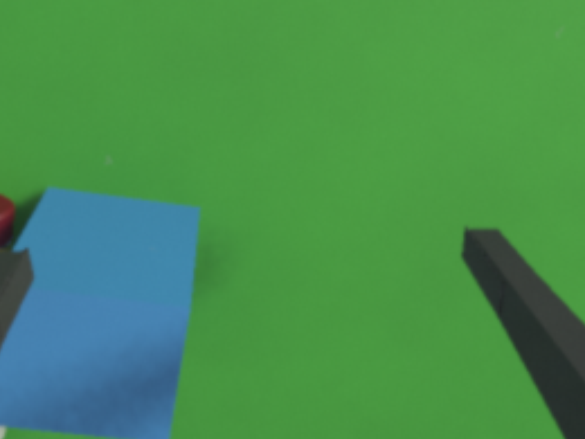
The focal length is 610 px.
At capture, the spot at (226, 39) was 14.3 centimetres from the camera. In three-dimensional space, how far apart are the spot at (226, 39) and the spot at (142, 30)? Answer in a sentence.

I get 2 centimetres.

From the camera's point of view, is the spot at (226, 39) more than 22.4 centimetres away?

nope

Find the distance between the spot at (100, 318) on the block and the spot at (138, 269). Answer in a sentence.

I get 1.4 centimetres.

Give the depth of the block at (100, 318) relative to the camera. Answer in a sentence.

The camera is 13.2 centimetres from the block at (100, 318).

